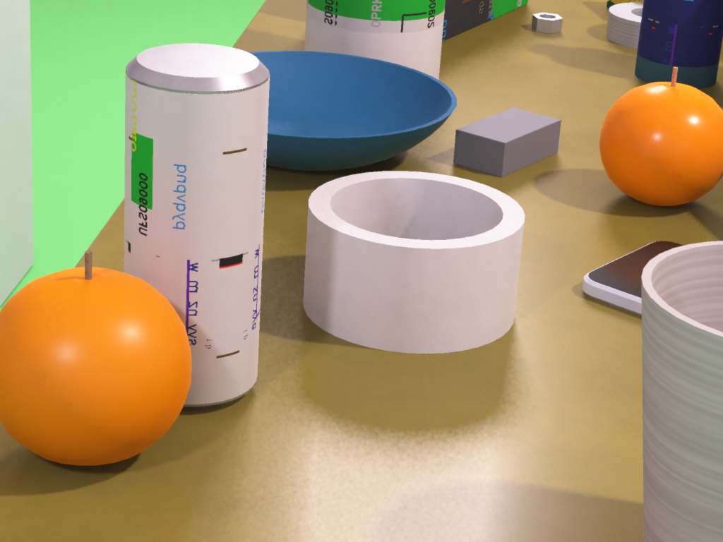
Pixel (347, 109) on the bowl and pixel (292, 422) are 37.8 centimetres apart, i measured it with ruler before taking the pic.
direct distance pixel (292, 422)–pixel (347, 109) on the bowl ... 37.8 centimetres
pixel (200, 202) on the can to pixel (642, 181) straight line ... 33 centimetres
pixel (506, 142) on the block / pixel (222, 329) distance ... 32.4 centimetres
